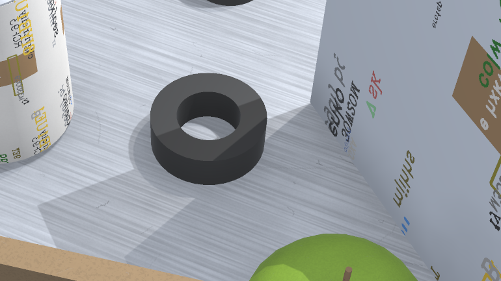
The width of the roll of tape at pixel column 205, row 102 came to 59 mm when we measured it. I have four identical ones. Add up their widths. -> 236 mm
